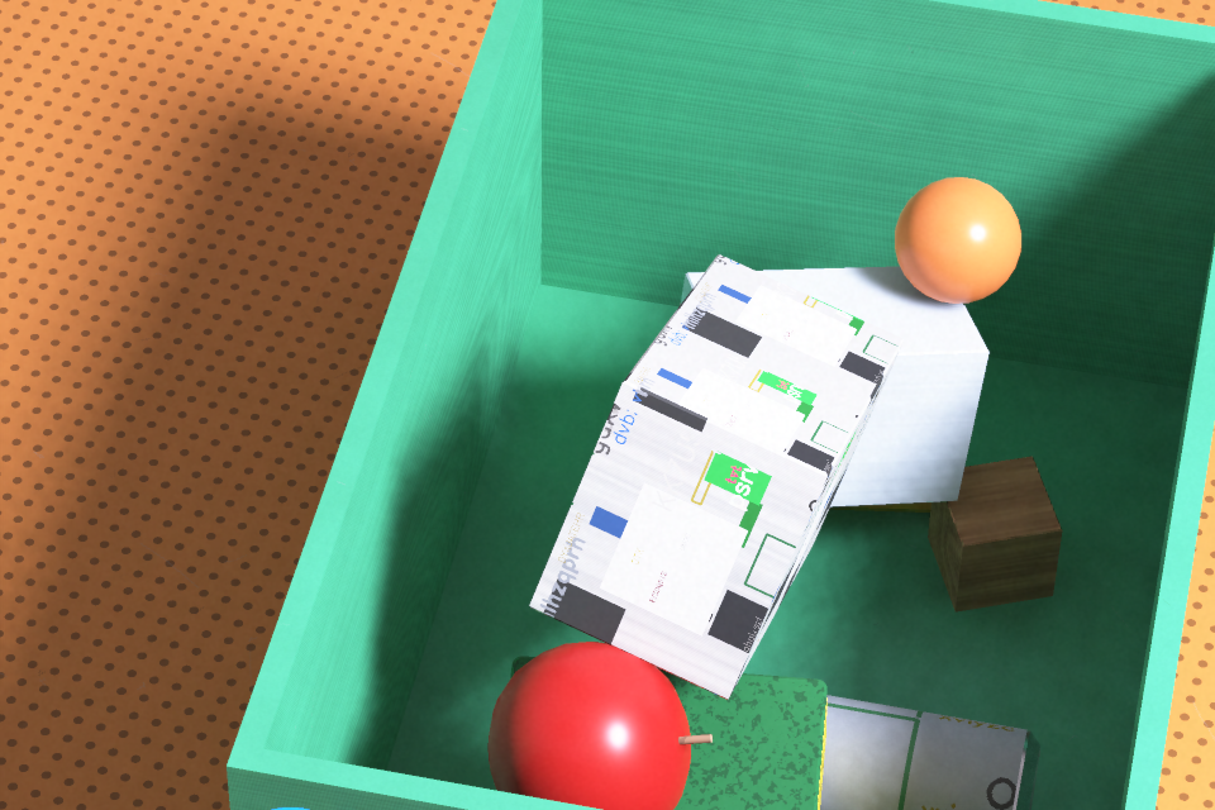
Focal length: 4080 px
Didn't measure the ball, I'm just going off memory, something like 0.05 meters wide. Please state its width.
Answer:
Approximately 0.04 meters.
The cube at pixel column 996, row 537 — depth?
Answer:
Approximately 1.4 meters.
